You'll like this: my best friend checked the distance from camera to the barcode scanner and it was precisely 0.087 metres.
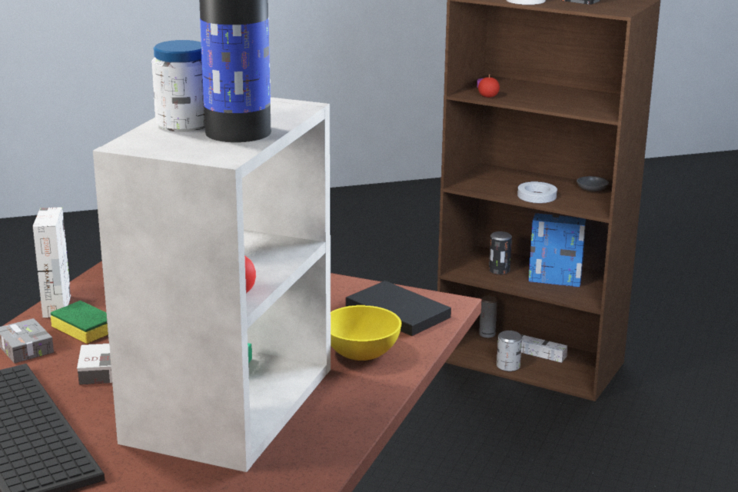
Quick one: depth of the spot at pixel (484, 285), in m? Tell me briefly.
It's roughly 3.67 metres from the lens.

